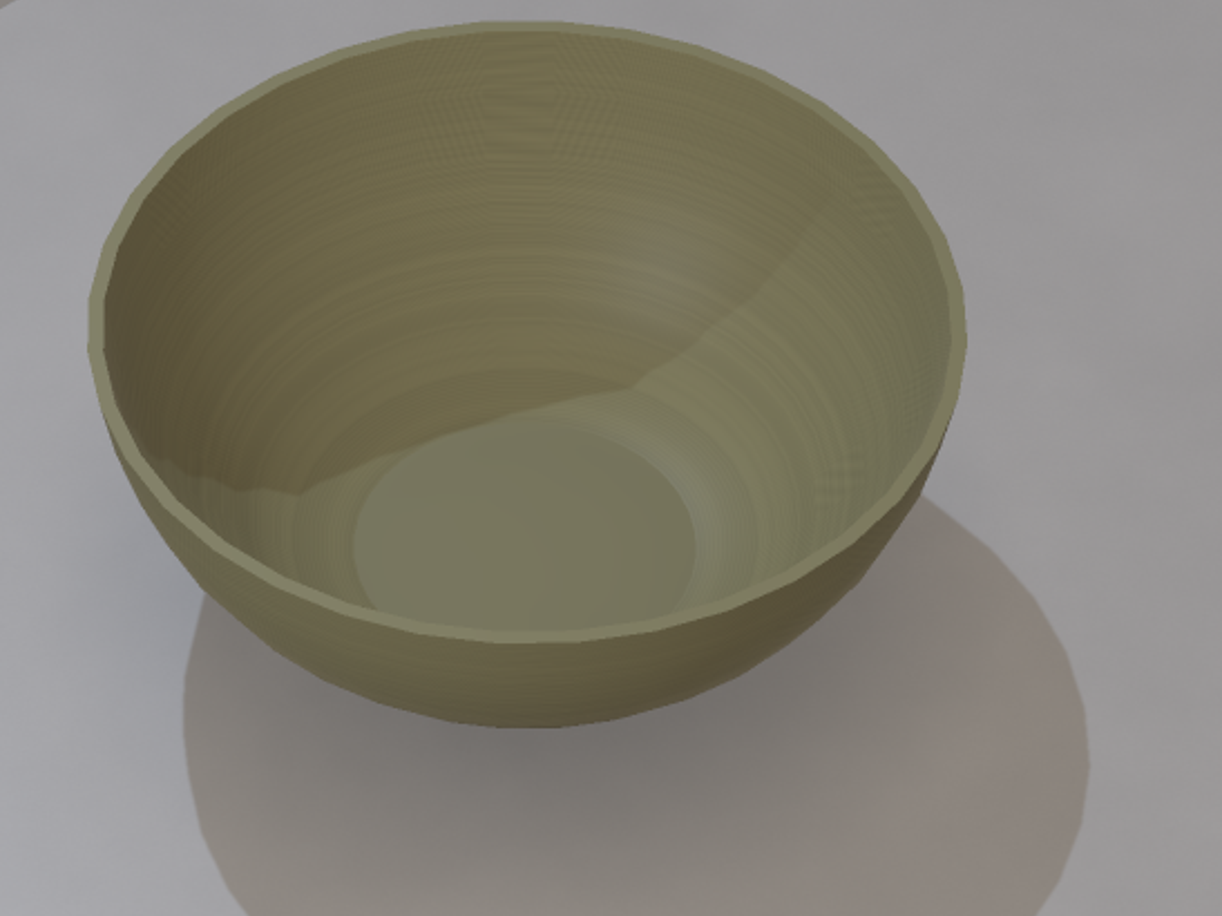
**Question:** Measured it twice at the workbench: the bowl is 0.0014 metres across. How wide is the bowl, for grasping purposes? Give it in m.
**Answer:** 0.0014 metres can't be right. It looks like about 0.16 metres.

